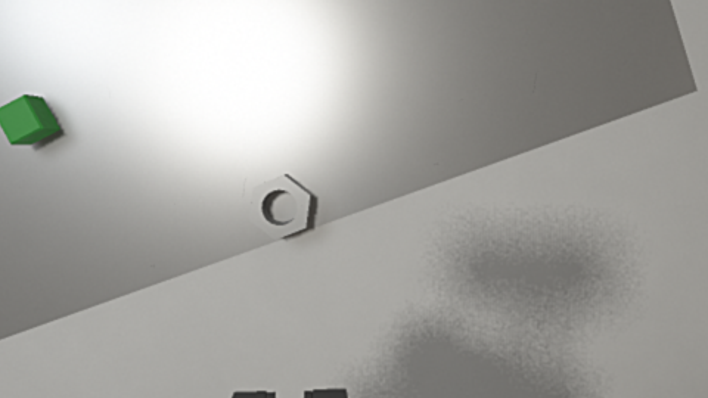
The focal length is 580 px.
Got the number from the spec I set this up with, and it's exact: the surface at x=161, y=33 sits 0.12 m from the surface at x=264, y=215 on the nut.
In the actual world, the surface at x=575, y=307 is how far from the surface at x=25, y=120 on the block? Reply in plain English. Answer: It comes to 0.33 m.
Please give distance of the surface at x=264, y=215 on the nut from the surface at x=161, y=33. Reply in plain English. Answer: I get 0.12 m.
